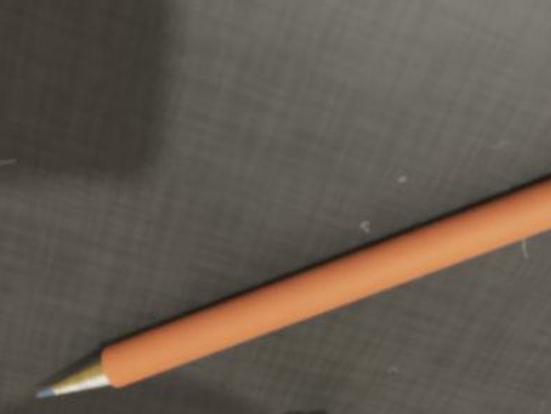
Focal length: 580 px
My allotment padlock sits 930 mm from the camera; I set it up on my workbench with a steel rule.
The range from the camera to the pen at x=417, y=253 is 101 mm.
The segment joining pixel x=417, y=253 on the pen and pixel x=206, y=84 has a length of 46 mm.
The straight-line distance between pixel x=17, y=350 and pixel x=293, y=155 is 68 mm.
